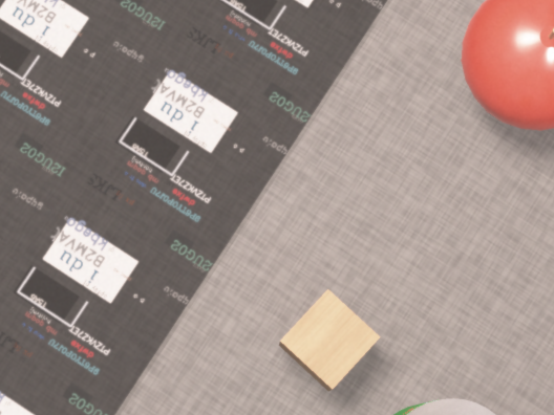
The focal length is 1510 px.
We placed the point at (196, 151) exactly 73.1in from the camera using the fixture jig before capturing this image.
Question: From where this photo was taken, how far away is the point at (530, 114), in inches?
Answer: 32.7in

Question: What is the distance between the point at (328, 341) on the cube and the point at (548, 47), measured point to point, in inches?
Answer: 7.8in

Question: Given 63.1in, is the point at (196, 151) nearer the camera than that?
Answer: no

